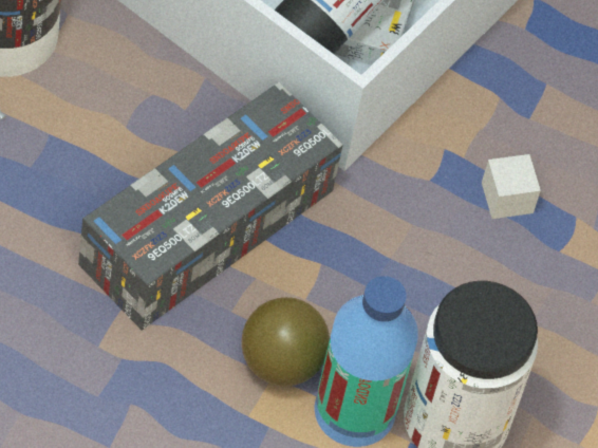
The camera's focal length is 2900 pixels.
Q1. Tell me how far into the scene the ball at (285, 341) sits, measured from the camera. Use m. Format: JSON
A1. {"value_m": 2.16}

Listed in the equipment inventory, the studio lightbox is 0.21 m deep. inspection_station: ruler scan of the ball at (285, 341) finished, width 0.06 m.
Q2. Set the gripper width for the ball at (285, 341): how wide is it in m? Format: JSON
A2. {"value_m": 0.06}

